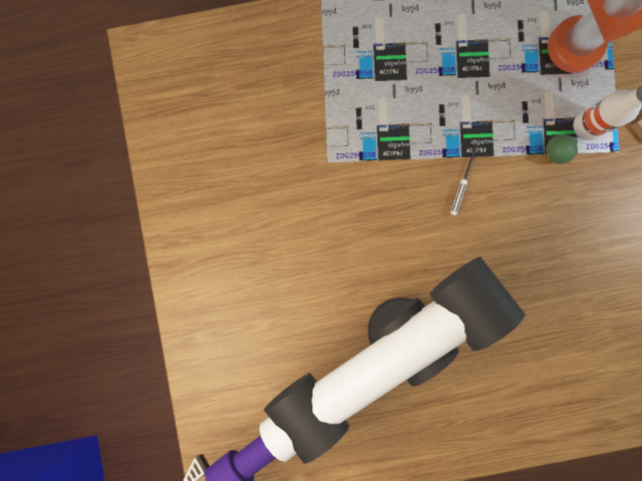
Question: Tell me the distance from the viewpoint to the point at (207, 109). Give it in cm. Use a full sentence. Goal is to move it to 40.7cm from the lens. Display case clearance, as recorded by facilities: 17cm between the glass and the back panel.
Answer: The depth at the point at (207, 109) is 121.3cm.

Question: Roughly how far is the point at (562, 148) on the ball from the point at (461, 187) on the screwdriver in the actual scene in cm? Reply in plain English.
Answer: Straight-line distance, the point at (562, 148) on the ball to the point at (461, 187) on the screwdriver: 19.8cm.

